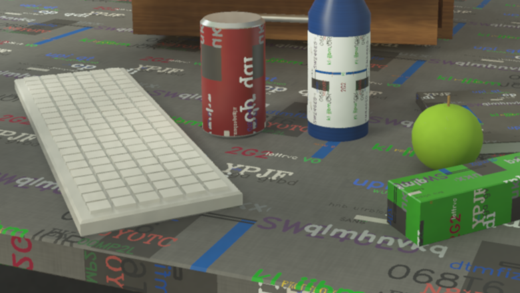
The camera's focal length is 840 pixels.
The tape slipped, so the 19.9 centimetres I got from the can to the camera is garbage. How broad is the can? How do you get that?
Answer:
Distance from the camera ≈ 85.9 cm
Endpoints: (201, 75), (264, 75)
Apparent span = 264 - 201 = 63 px
Real span = distance from the camera × apparent span / focal length = 85.9 × 63 / 840 = 6.4 cm
